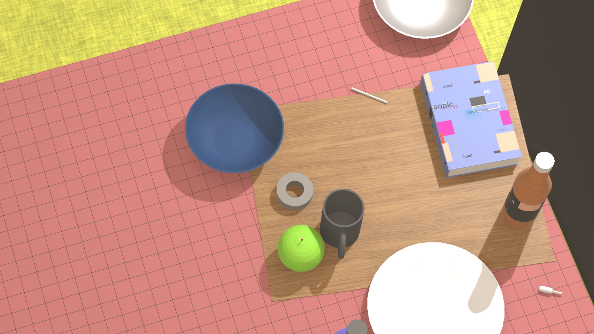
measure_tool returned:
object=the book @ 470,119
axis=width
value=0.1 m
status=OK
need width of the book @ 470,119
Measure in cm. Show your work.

Actual size = 10.0 cm (your figure)
No estimate is needed, so the answer is 10.0 cm.
